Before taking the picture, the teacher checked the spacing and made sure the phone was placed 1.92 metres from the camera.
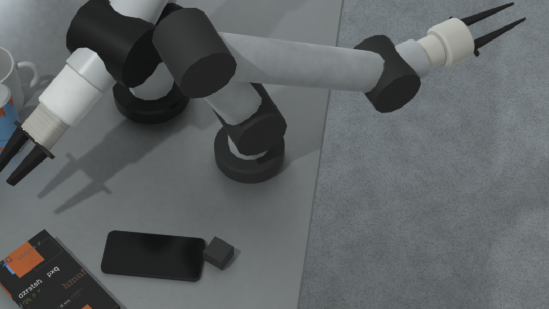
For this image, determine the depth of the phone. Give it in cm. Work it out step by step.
Distance from the camera = 192.0 cm (given)
There's nothing to calculate: the depth is 192.0 cm.
